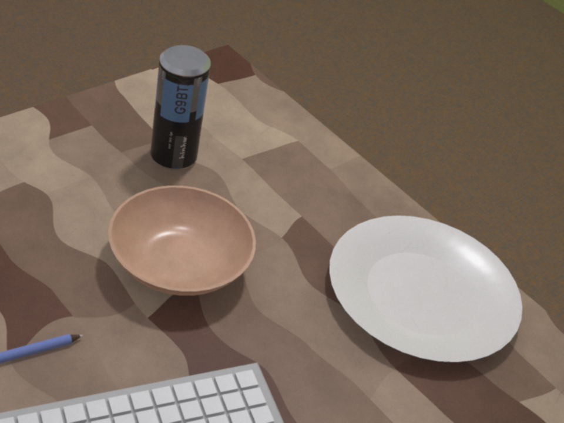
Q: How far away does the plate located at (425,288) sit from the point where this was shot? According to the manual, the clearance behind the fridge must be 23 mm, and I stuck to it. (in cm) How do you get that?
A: Actual span ≈ 19.1 cm
Opposite edges: (330, 257), (520, 320)
Span in the image = sqrt((520 - 330)^2 + (320 - 257)^2) = 200 px
Focal length ≈ 900 px
Depth = focal length * actual span / span in the image = 900 * 19.1 / 200 = 86.0 cm
